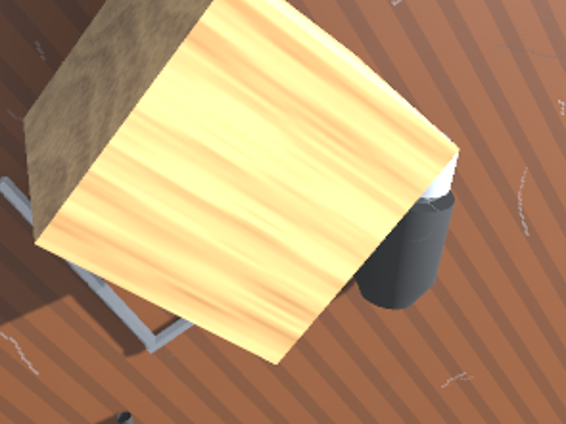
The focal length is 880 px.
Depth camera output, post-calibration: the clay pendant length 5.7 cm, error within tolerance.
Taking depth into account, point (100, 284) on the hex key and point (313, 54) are 9 cm apart.
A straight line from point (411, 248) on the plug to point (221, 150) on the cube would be 7.4 cm long.
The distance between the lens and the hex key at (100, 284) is 20.2 cm.
